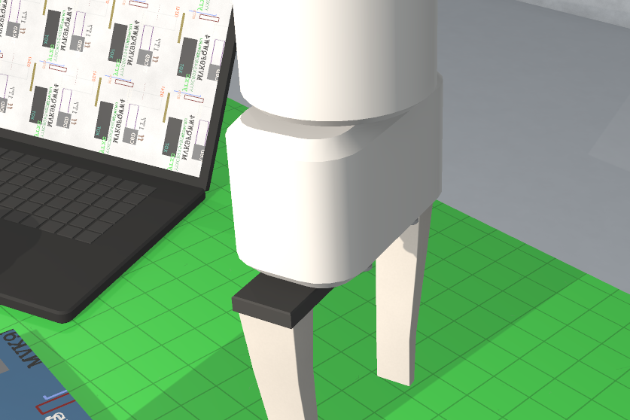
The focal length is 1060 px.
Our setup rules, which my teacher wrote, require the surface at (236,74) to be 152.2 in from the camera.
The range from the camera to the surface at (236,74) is 117.9 in.
